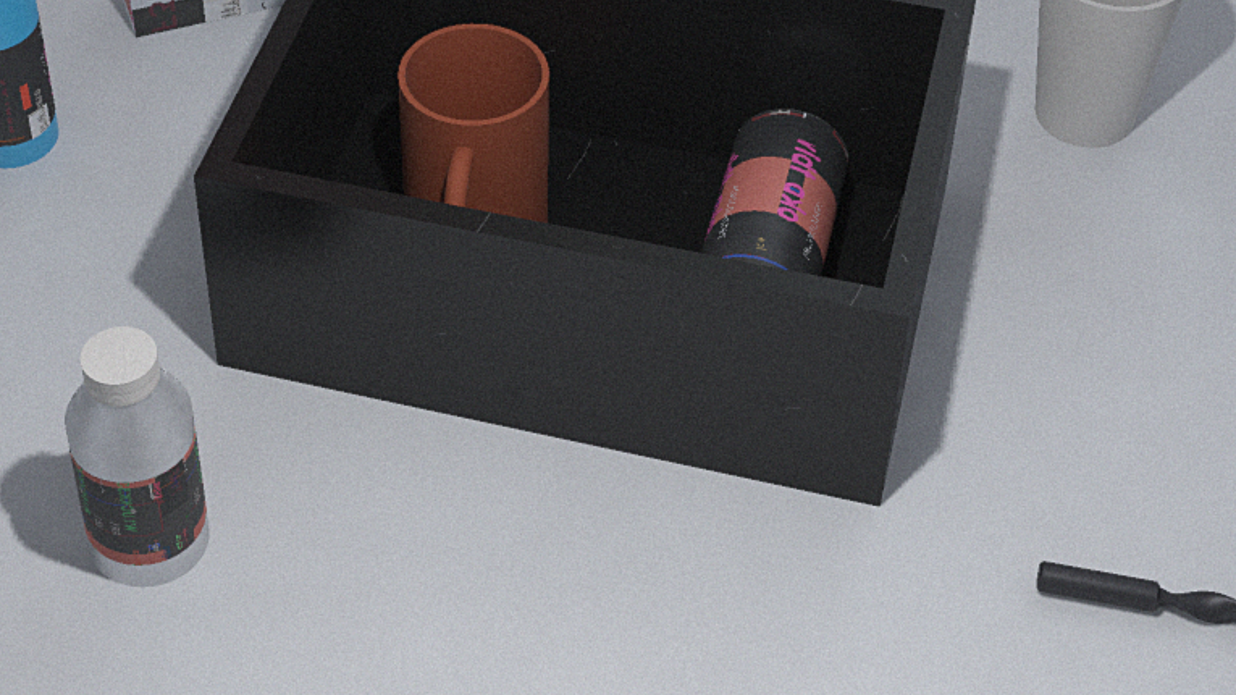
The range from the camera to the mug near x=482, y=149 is 1097 mm.
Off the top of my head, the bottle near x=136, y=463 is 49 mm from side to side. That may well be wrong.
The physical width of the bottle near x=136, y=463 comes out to 50 mm.
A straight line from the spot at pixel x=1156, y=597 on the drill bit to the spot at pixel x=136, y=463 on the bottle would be 414 mm long.
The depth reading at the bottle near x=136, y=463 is 974 mm.
